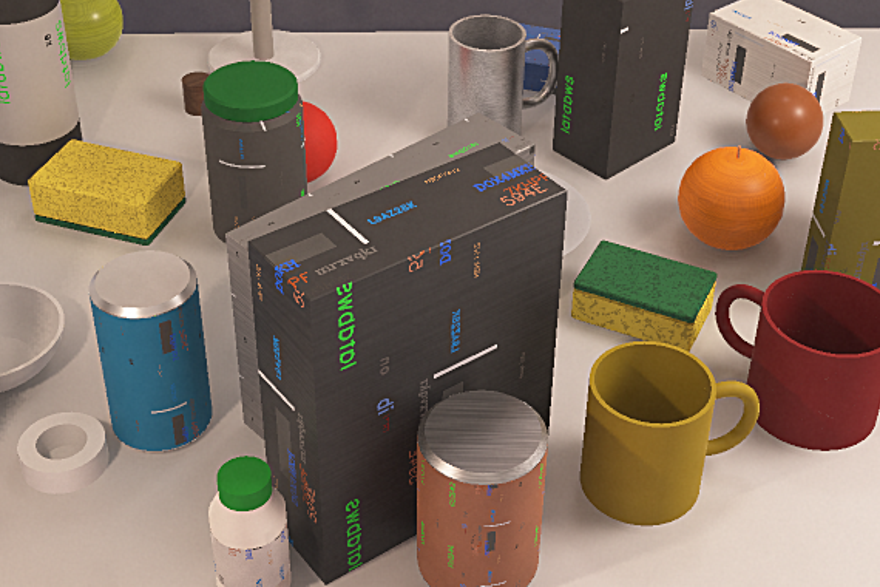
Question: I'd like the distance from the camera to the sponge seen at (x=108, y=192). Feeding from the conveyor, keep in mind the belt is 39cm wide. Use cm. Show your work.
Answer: Real size: about 11.7 cm
Opposite edges: (34, 175), (182, 208)
Size in the image = sqrt((182 - 34)^2 + (208 - 175)^2) = 152 px
Focal length: about 1390 px
Depth = focal length * real size / size in the image = 1390 * 11.7 / 152 = 107.0 cm
